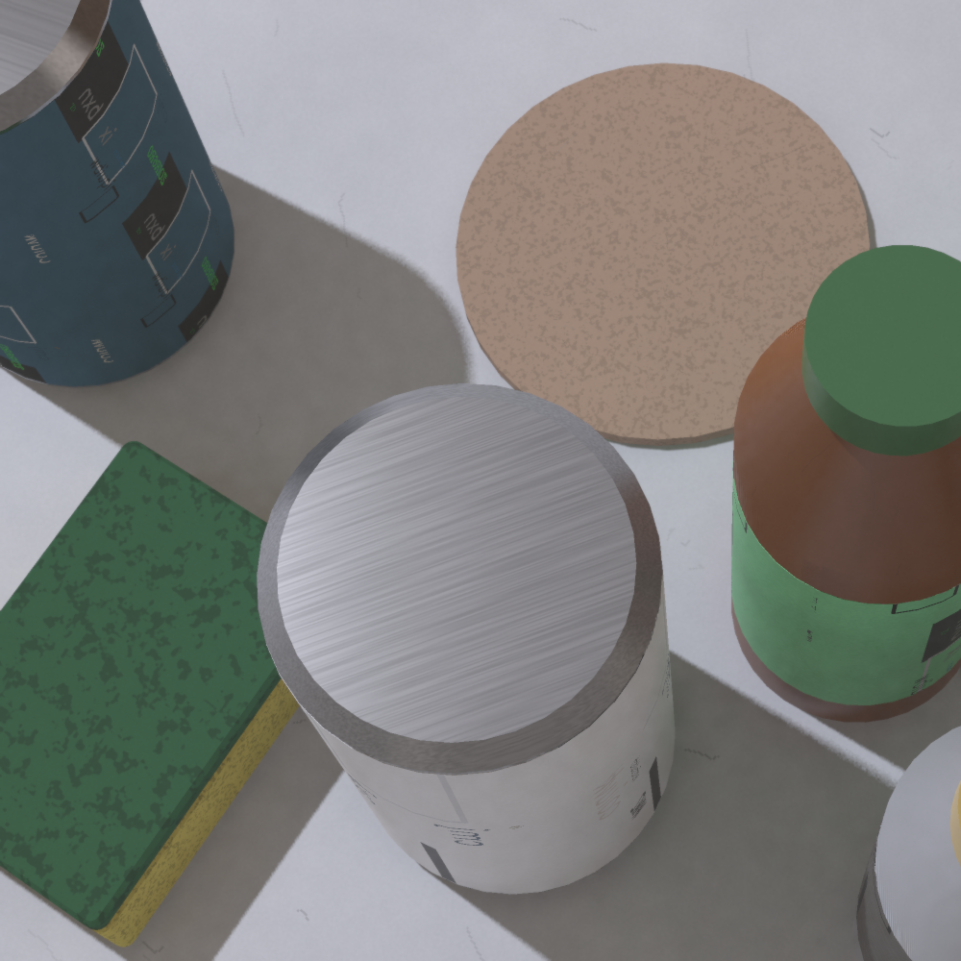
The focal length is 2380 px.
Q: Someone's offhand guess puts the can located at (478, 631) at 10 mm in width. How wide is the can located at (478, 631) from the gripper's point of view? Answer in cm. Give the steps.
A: Depth ≈ 38.5 cm
Edge pixels: (327, 744), (653, 521)
Size in pixels = √((653 - 327)² + (744 - 521)²) = 395 px
True size = depth · size in pixels / focal length = 38.5 · 395 / 2380 = 6.4 cm
